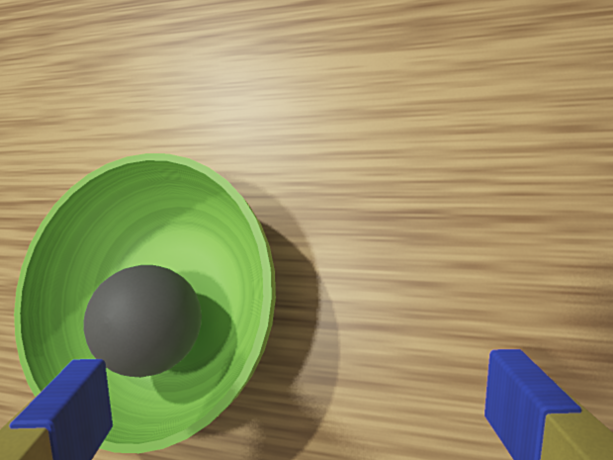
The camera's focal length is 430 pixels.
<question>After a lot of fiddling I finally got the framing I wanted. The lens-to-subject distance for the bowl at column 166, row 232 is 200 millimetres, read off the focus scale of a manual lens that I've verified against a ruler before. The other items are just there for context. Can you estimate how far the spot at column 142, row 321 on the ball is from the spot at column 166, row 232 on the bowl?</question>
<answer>59 millimetres</answer>
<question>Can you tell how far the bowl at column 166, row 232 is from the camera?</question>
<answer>200 millimetres</answer>
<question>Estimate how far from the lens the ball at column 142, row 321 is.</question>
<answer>150 millimetres</answer>
